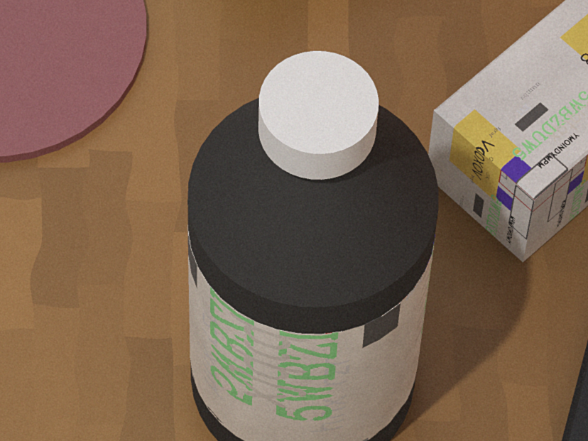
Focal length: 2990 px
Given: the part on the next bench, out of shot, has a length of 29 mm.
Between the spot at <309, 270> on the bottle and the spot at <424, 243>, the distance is 34 mm.
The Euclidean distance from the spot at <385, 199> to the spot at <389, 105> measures 166 mm.
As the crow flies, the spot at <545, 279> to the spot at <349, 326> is 132 mm.
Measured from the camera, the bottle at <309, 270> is 772 mm away.
